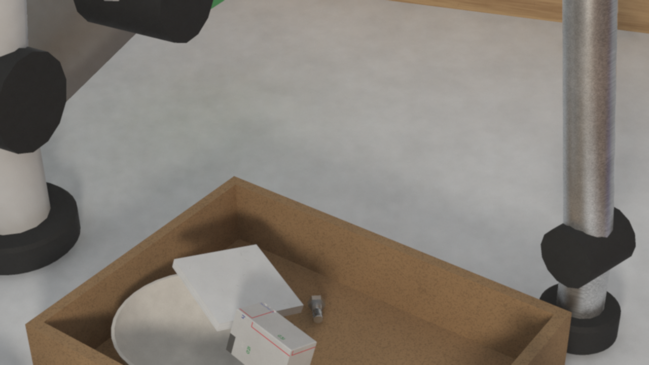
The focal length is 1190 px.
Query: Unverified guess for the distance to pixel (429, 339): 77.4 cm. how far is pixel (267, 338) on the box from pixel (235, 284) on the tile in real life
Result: Approx. 11.2 cm
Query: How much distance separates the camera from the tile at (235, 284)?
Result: Approx. 112.3 cm
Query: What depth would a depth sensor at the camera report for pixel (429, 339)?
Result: Approx. 116.8 cm
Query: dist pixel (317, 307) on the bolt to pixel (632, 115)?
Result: Approx. 56.7 cm
